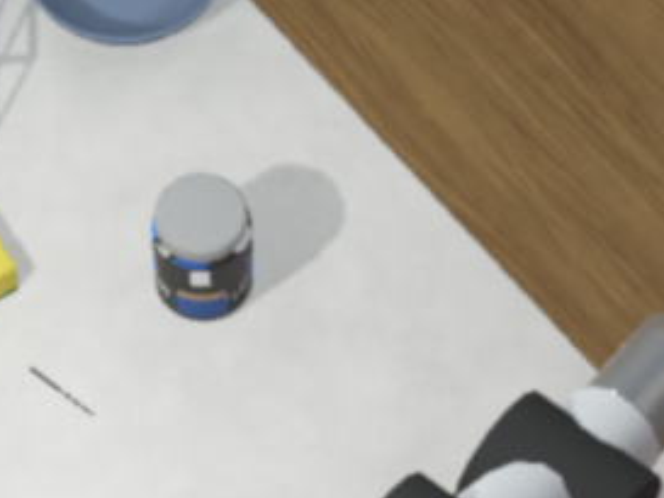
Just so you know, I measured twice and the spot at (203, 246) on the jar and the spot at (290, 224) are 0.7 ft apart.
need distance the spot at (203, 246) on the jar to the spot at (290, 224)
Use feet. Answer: 0.7 ft.
